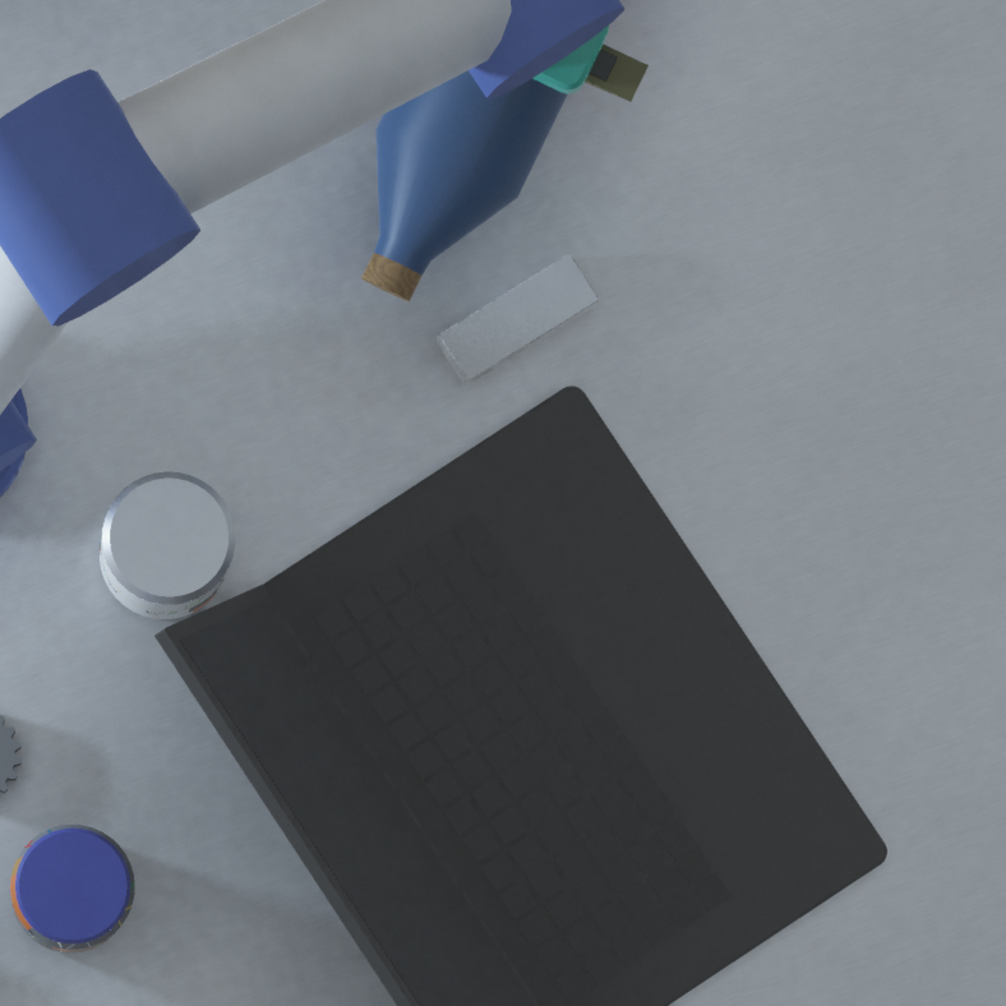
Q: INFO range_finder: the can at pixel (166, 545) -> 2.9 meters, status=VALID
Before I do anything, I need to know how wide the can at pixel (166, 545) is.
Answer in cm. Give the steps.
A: Depth ≈ 290.0 cm (your figure)
Endpoints: (104, 518), (226, 571)
Span in pixels = √((226 − 104)² + (571 − 518)²) = 133 px
Focal length ≈ 5240 px
Actual span = depth × span in pixels ÷ focal length = 290.0 × 133 ÷ 5240 = 7.4 cm
